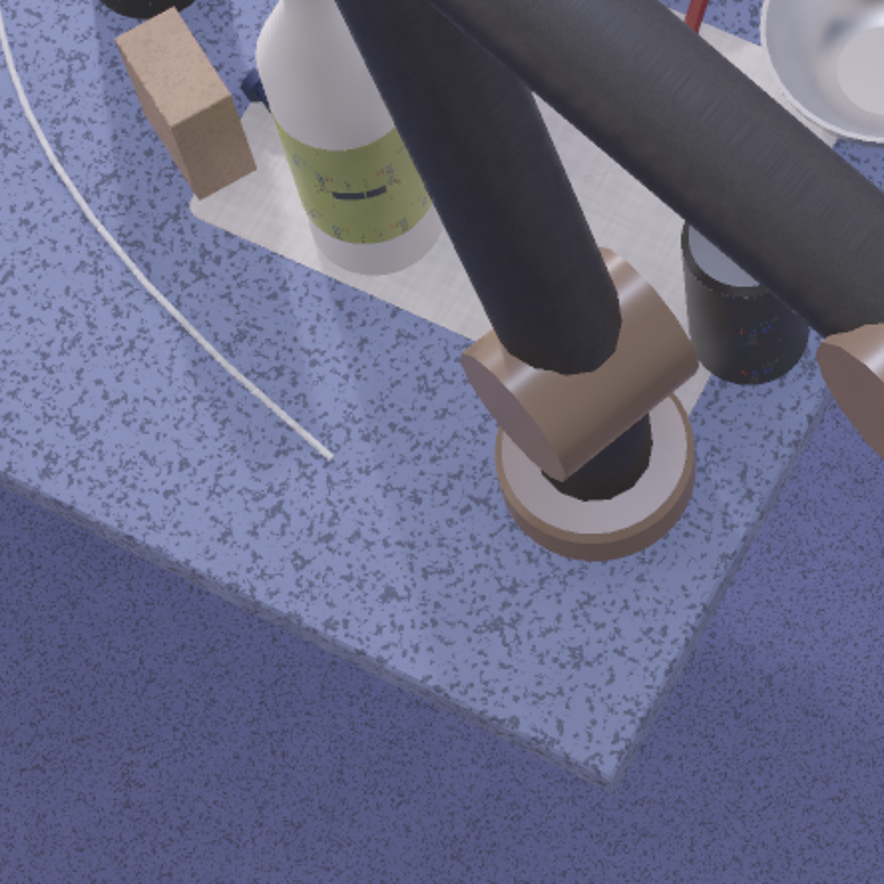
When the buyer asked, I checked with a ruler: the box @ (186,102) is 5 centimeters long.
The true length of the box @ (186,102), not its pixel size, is 5 centimeters.
